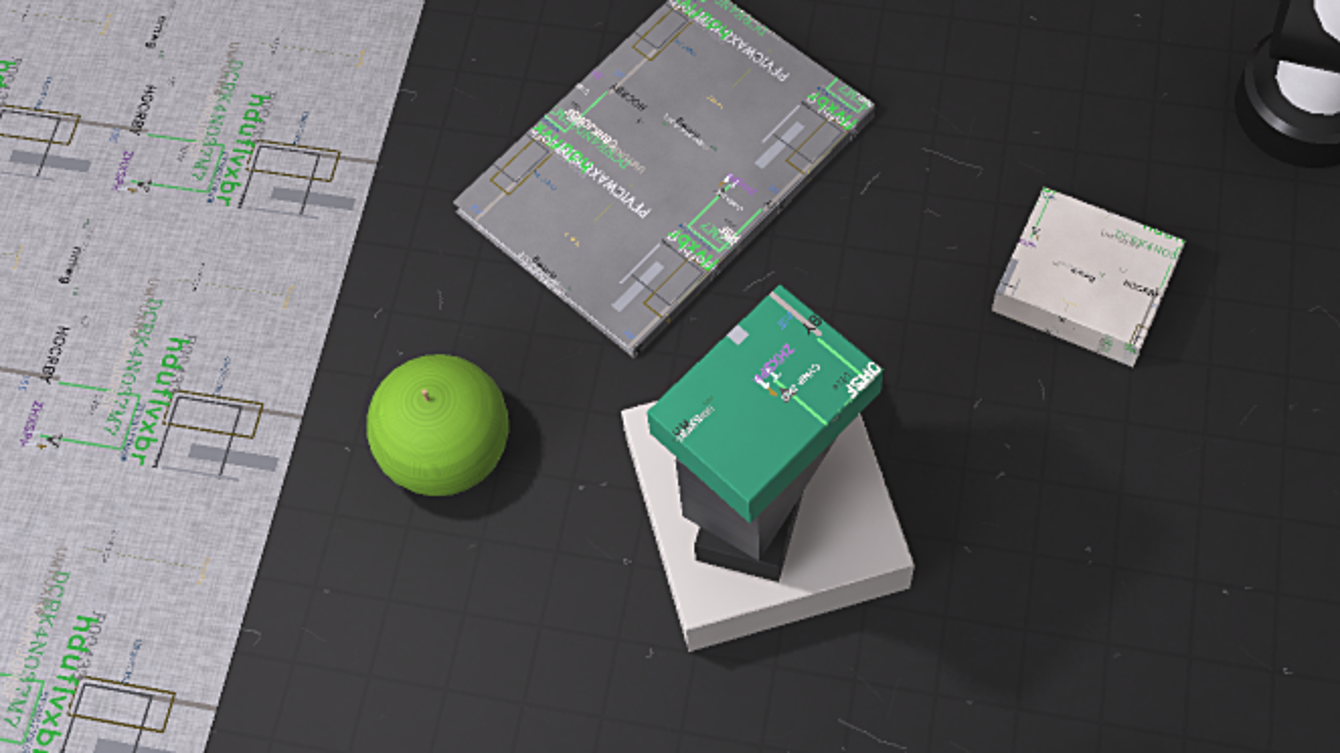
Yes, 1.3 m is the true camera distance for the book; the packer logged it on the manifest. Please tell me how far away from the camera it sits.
1.3 m

